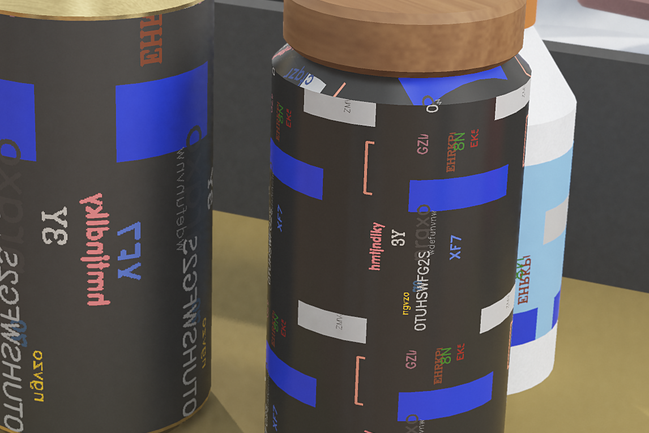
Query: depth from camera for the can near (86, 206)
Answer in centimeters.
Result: 44.4 centimetres
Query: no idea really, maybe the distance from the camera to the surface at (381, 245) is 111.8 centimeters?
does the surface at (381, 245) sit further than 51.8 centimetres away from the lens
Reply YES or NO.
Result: NO
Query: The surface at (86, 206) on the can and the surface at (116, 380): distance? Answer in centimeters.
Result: 4.9 centimetres
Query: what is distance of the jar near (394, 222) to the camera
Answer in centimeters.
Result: 41.8 centimetres
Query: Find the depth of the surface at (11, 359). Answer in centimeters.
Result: 46.4 centimetres
